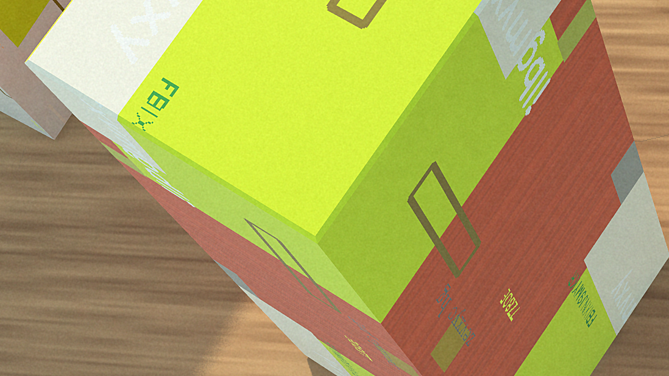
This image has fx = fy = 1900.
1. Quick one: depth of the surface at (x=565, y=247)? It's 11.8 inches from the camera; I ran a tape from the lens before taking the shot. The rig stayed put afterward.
From what you told me, 11.8 inches.
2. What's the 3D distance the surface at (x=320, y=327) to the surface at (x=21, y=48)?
I get 4.1 inches.
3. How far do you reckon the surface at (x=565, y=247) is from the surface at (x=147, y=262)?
It comes to 4.3 inches.
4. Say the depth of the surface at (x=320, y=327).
The depth is 11.9 inches.
